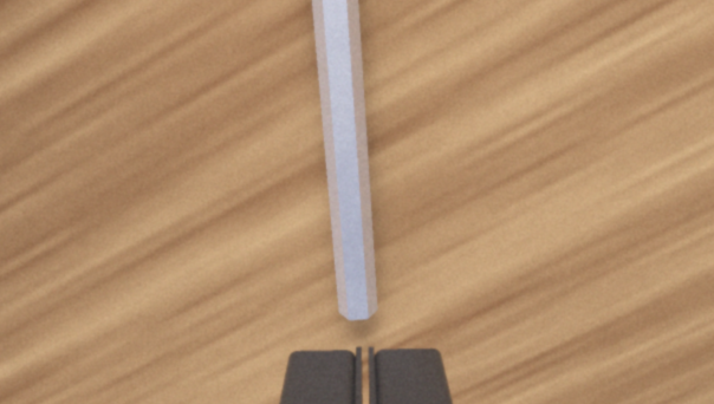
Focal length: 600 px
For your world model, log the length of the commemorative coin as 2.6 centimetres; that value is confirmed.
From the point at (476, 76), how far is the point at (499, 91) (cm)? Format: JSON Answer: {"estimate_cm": 0.6}
